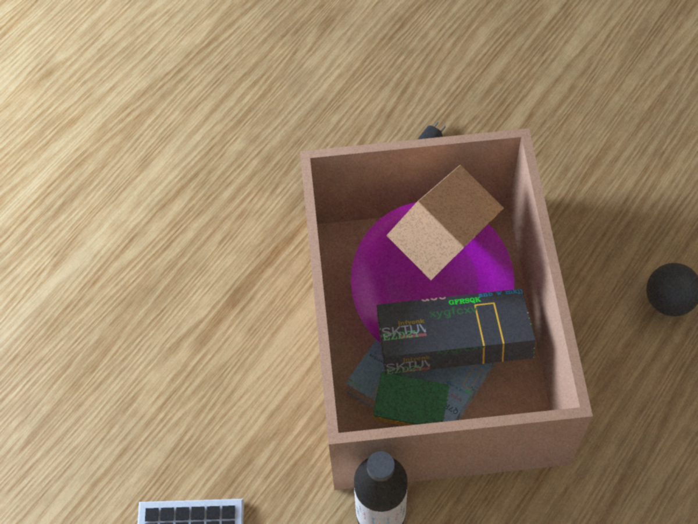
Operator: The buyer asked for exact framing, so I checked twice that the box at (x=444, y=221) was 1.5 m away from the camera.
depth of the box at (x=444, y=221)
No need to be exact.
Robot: 1.5 m
